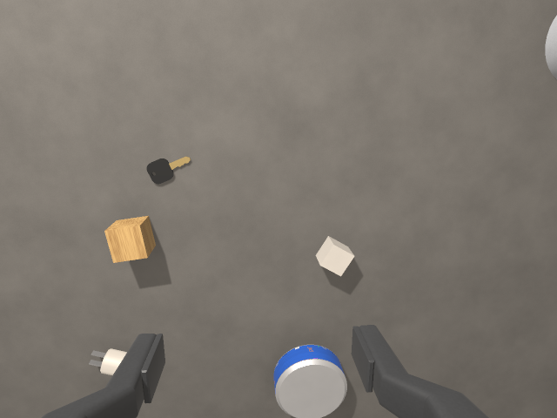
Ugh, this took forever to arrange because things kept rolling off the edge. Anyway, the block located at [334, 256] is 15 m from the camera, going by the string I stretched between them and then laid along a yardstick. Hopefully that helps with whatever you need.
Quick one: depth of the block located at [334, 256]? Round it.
15 m can't be right. It looks like about 15 inches.
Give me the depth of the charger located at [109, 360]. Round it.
about 16 inches
